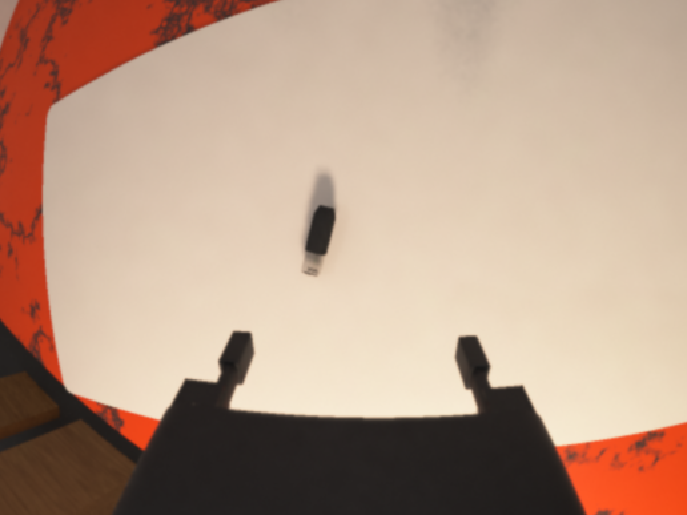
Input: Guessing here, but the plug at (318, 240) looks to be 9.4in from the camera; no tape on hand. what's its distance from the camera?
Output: 9.8in
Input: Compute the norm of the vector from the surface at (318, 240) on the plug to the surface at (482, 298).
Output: 4.4in
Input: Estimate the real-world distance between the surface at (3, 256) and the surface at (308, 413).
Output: 20.4in
